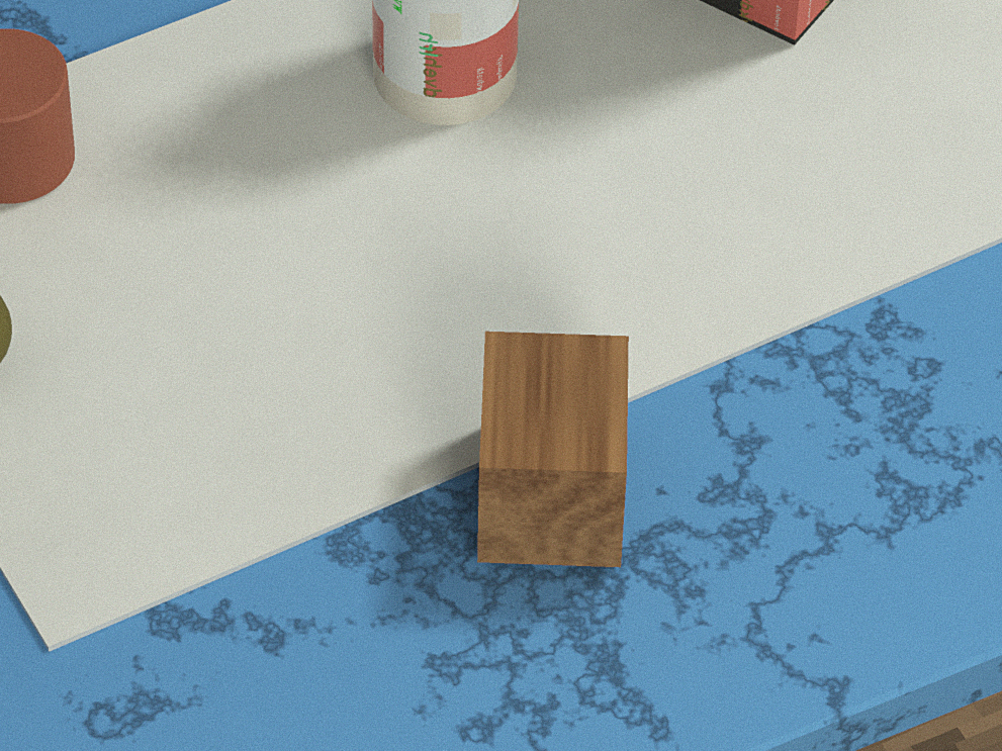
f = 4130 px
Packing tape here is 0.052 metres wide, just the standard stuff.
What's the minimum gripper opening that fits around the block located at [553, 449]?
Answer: 0.05 metres
